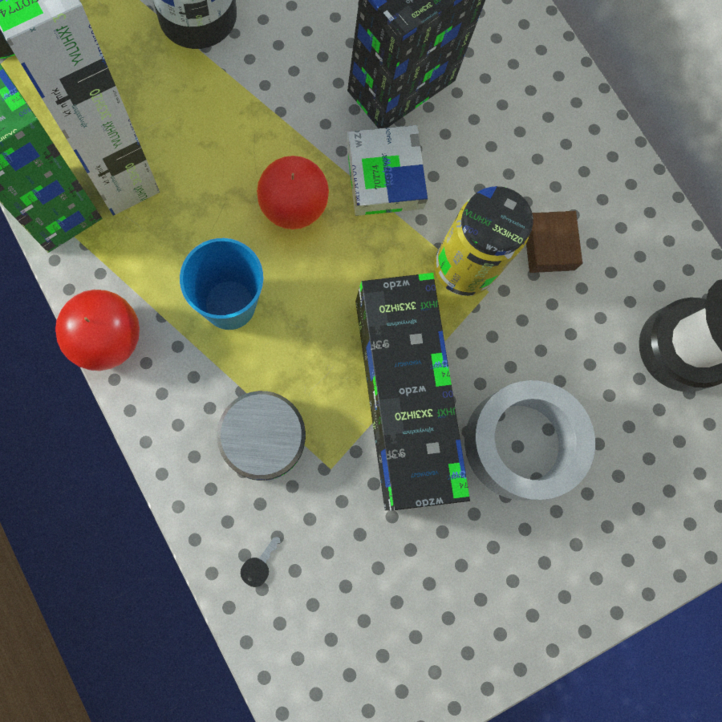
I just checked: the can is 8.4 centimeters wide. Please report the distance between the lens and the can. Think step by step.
Real span = 8.4 cm (given)
Edge pixels: (217, 435), (305, 435)
Apparent span = 305 - 217 = 88 px
Focal length ≈ 770 px
Distance from the camera = focal length * real span / apparent span = 770 * 8.4 / 88 = 73.5 cm
